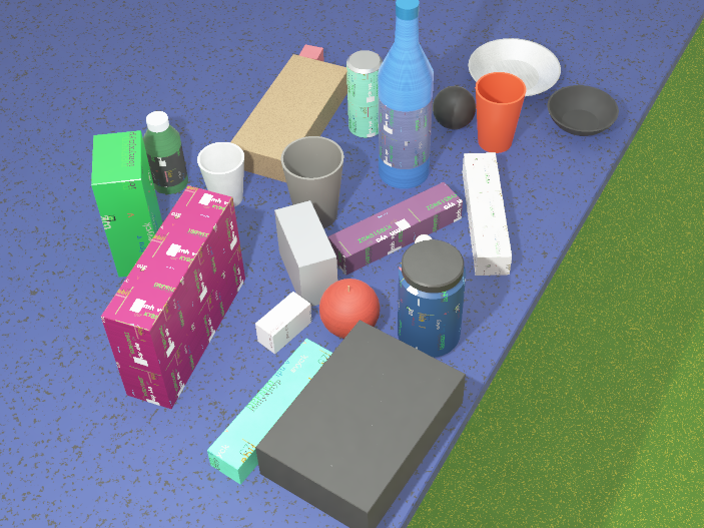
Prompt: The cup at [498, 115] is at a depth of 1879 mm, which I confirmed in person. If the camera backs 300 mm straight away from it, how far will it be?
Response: Going by the figure you gave, it's 2179 mm.

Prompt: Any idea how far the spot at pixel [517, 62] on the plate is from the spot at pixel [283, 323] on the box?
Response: The Euclidean distance from the spot at pixel [517, 62] on the plate to the spot at pixel [283, 323] on the box measures 833 mm.

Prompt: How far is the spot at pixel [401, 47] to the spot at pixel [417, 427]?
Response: Straight-line distance, the spot at pixel [401, 47] to the spot at pixel [417, 427]: 627 mm.

